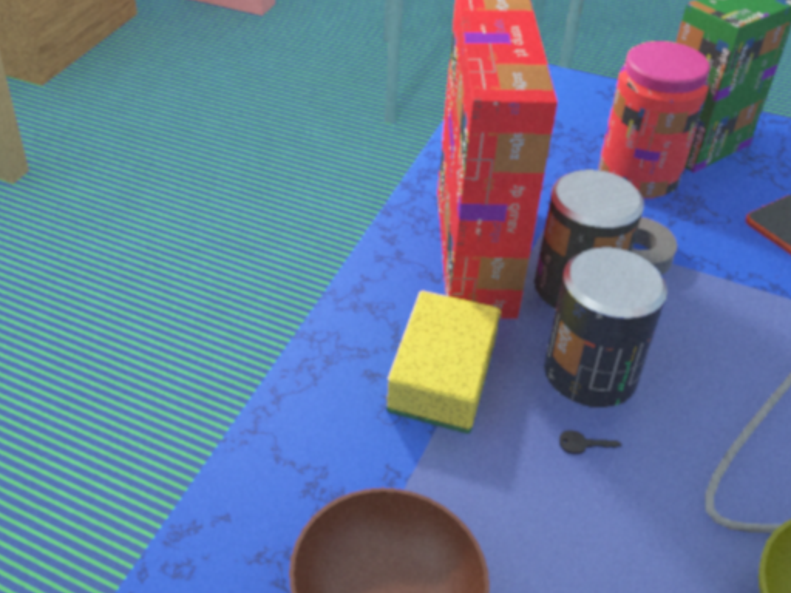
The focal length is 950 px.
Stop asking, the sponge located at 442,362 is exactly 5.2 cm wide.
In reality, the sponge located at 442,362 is 5.2 cm wide.
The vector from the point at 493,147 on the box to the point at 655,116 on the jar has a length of 19.6 cm.
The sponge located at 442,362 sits 55.9 cm from the camera.
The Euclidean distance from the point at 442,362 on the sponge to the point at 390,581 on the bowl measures 13.1 cm.
